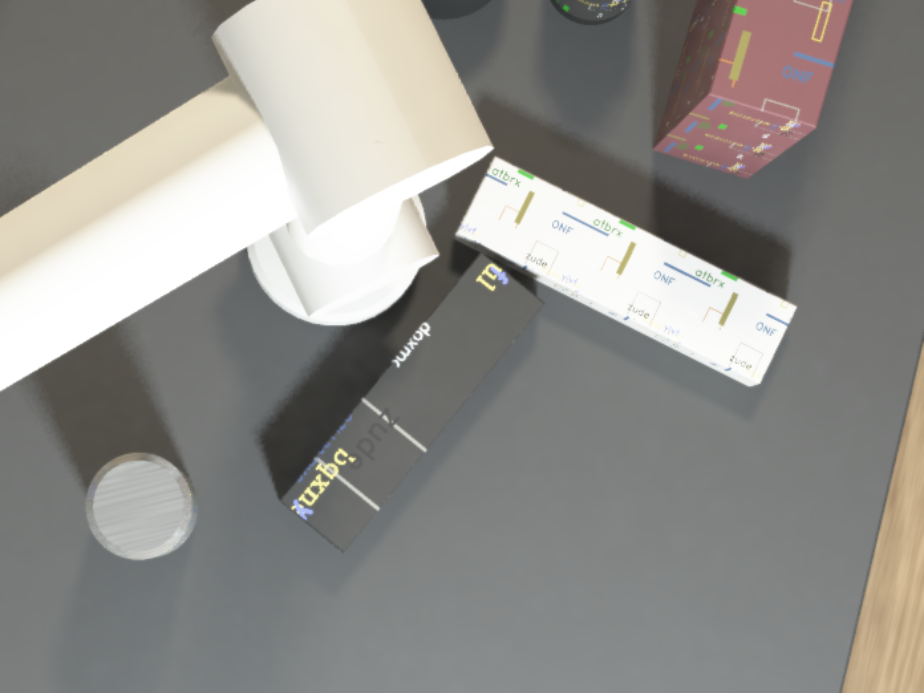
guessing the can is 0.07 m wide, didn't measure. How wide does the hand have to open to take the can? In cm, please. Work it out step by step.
Depth ~ 140.8 cm
Opposite edges: (102, 468), (179, 545)
Span in the image = sqrt((179 - 102)**2 + (545 - 468)**2) = 109 px
Focal length ~ 2840 px
True span = depth * span in the image / focal length = 140.8 * 109 / 2840 = 5.4 cm
